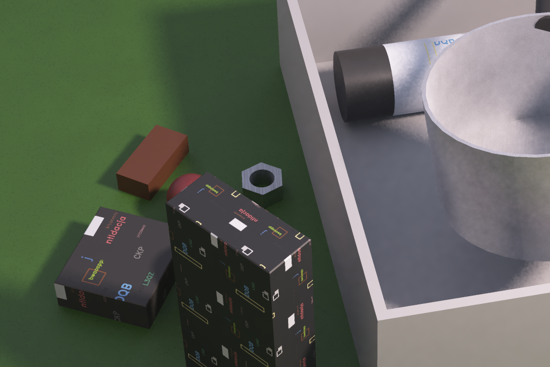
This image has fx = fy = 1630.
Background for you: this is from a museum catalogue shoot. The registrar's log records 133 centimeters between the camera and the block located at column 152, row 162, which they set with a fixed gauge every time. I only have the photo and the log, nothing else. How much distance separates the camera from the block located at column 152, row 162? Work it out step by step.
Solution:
Depth = 133.0 cm (from the question)
Answer: 133.0 cm
